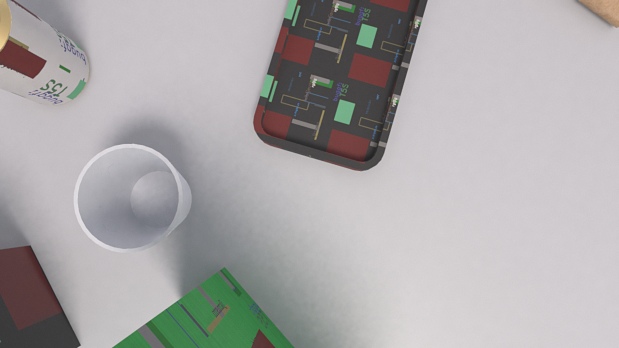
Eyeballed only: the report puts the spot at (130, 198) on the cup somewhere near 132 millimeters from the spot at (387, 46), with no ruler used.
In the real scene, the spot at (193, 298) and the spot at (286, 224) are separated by 144 millimeters, point to point.
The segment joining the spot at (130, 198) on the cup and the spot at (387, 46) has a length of 277 millimeters.
